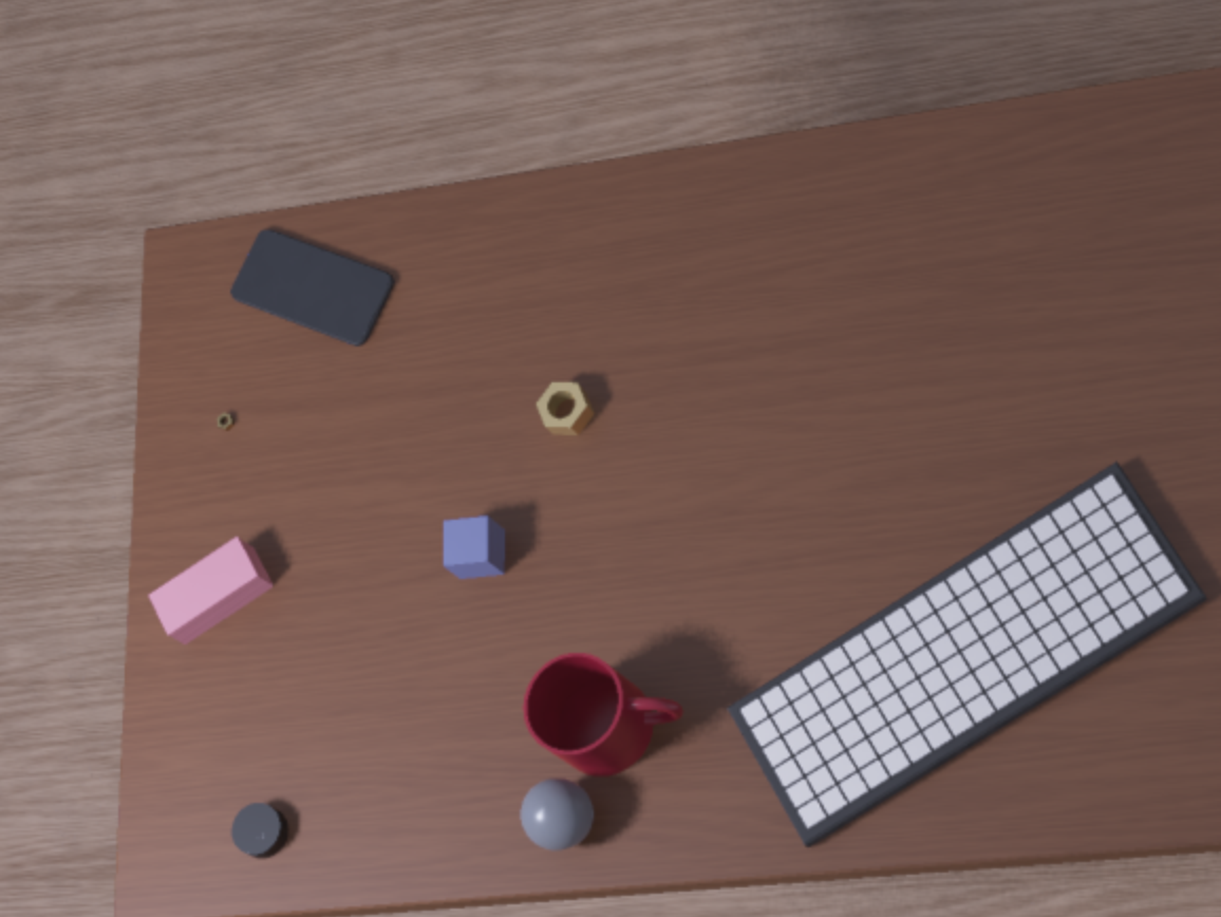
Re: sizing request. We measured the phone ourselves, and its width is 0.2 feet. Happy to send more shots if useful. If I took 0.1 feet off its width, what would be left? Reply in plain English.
Going by the figure you gave, it's 0.1 feet.
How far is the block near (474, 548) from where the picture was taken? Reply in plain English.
7 feet from the camera.
